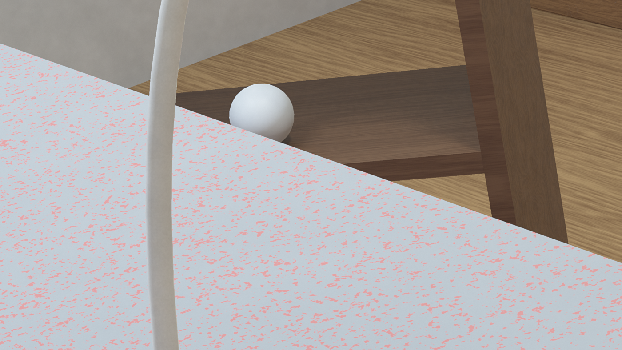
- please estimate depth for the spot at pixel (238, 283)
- Around 112 cm.
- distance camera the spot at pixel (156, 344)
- Around 78 cm.
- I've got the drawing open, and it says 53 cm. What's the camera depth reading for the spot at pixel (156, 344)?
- 53 cm.
